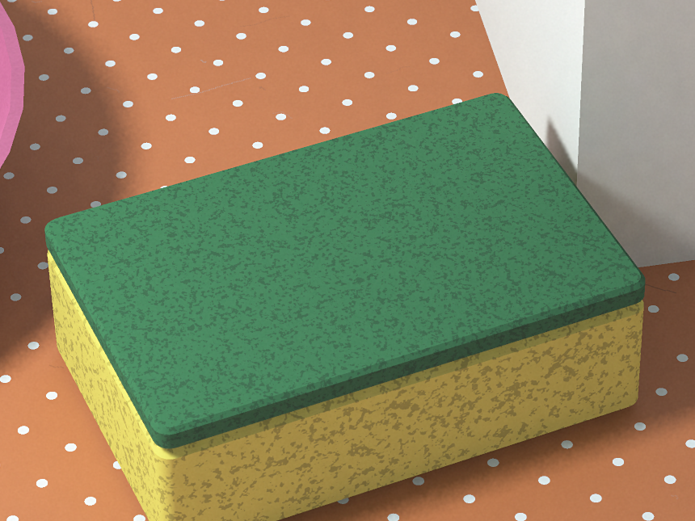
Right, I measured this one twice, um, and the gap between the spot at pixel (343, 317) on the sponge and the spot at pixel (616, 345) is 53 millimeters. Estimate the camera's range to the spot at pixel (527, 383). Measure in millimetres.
581 millimeters from the camera.

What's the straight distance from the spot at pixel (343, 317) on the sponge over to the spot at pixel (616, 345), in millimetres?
It's 53 millimeters.

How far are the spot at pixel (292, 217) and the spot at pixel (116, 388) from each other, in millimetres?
It comes to 50 millimeters.

